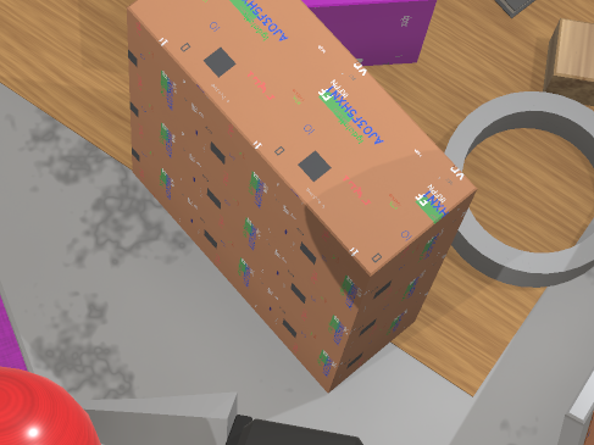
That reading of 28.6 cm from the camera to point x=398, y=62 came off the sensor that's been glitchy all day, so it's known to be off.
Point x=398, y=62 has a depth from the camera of 100.8 cm.
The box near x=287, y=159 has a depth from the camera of 77.6 cm.
